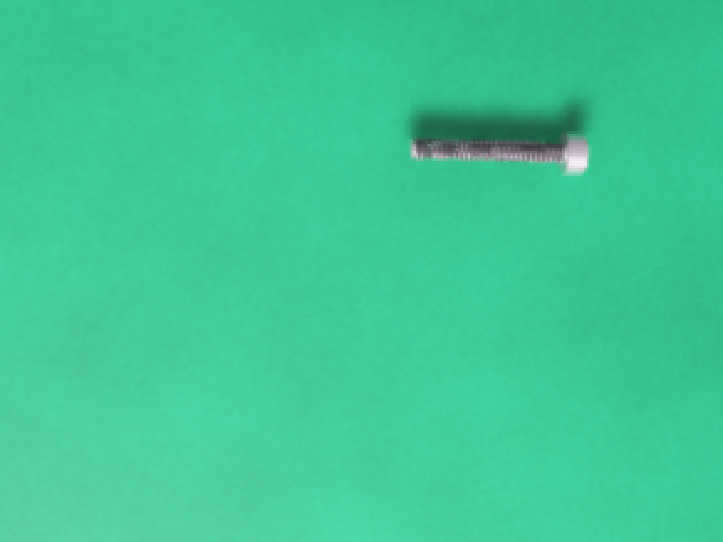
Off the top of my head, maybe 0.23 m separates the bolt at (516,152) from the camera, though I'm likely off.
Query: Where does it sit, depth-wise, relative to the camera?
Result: 0.205 m
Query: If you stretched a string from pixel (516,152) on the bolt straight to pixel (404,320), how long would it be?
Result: 0.028 m
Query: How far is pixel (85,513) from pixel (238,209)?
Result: 0.045 m
